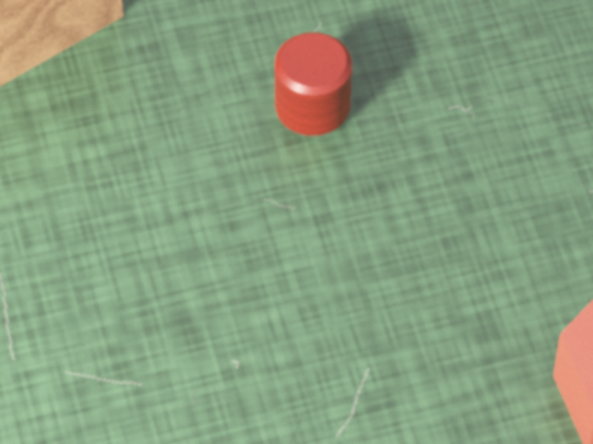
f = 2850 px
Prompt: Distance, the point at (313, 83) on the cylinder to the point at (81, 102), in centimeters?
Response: 6.3 cm

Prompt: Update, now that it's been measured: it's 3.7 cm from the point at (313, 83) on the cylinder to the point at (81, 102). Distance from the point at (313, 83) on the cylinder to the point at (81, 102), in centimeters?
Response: 3.7 cm

